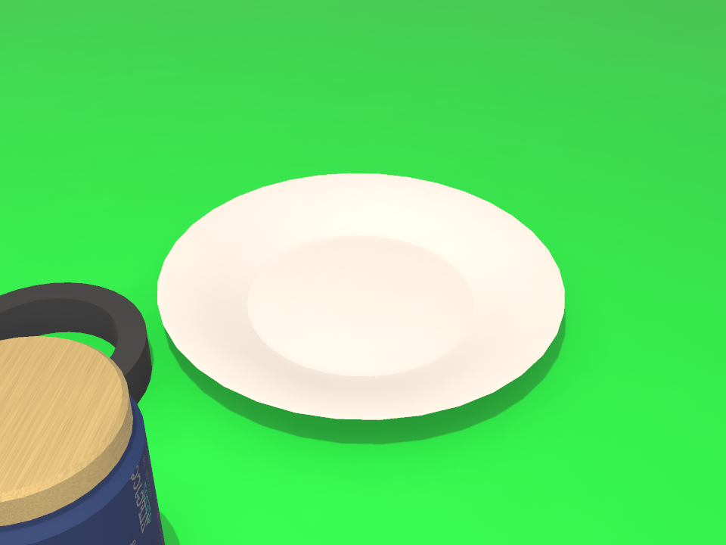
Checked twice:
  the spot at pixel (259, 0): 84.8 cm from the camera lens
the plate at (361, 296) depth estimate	48.9 cm.
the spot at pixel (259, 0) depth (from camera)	84.8 cm.
